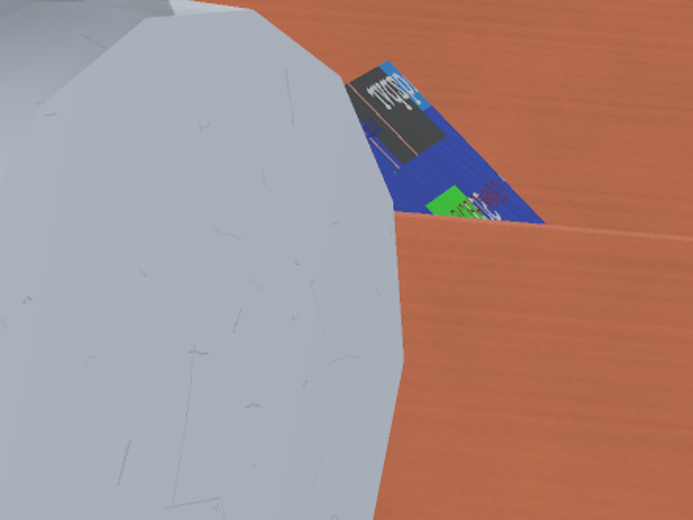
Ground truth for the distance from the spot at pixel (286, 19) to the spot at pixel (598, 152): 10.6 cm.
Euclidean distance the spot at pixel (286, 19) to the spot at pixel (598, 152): 10.6 cm
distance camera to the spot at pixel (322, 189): 109.4 cm
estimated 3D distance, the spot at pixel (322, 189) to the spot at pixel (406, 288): 25.8 cm
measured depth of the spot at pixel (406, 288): 135.1 cm
